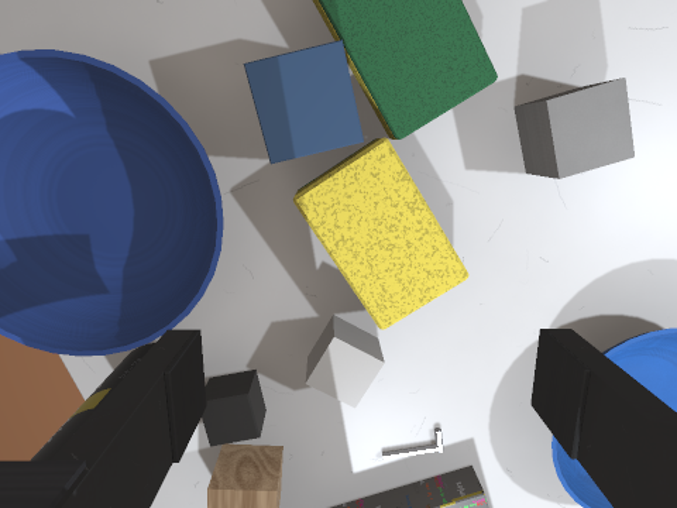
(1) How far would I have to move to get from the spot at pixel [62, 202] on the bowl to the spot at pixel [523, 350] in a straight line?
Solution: I get 299 mm.
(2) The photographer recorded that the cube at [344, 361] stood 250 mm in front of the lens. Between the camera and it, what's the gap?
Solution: 250 mm from the camera.
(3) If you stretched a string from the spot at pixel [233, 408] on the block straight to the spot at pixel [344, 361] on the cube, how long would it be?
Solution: It comes to 70 mm.
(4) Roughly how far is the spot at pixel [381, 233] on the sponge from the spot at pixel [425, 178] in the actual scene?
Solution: Straight line: 51 mm.
